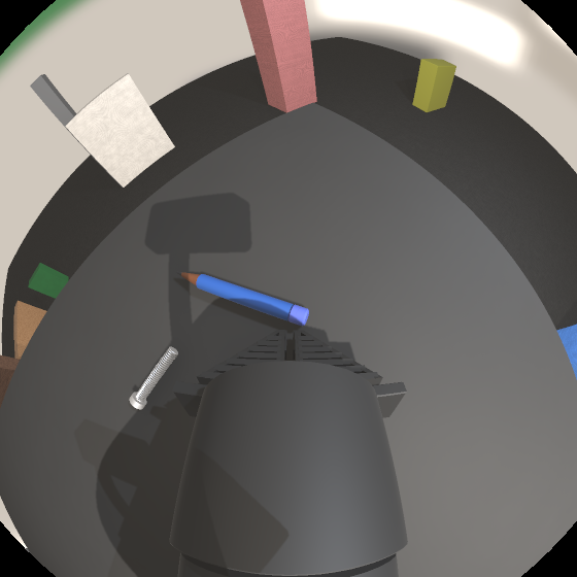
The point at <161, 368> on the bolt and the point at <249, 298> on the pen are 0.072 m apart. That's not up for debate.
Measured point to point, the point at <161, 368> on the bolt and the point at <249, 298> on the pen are 0.072 m apart.
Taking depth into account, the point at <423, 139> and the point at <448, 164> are 0.293 m apart.
